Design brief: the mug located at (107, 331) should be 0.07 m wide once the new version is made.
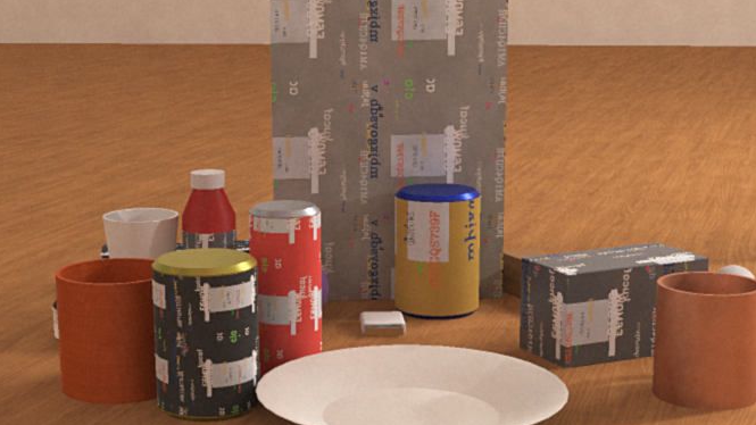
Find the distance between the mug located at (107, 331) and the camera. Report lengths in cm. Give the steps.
Physical size ≈ 7.1 cm
Edge pixels: (59, 331), (154, 330)
Size in the image = sqrt((154 - 59)^2 + (331 - 330)^2) = 95 px
Focal length ≈ 1420 px
Distance from the camera = focal length * physical size / size in the image = 1420 * 7.1 / 95 = 106.1 cm
